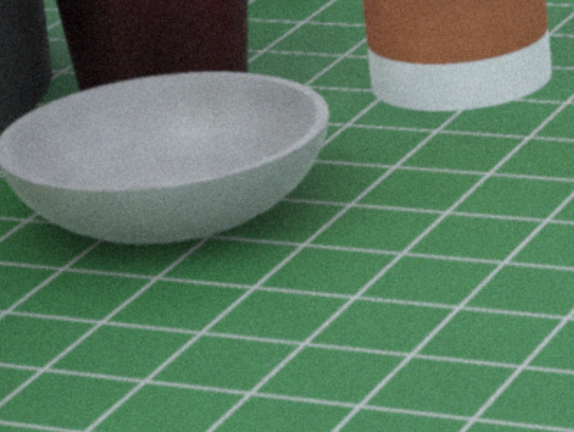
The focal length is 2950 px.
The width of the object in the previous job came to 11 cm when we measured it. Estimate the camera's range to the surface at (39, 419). 72.6 cm
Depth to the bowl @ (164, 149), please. 87.4 cm
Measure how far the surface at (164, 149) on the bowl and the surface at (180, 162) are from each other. 0.7 cm
